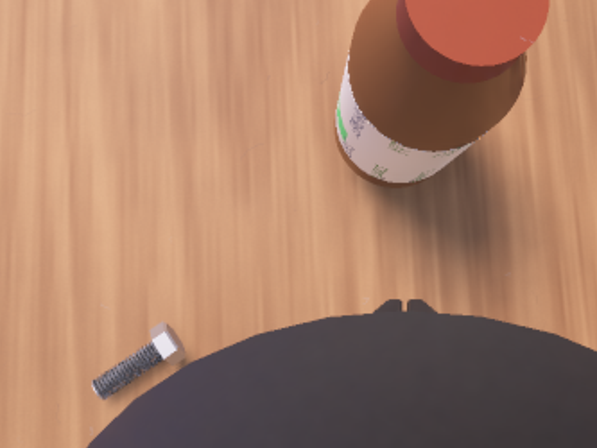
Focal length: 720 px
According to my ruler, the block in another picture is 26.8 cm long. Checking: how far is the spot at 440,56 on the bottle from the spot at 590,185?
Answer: The straight-line distance between the spot at 440,56 on the bottle and the spot at 590,185 is 15.4 cm.
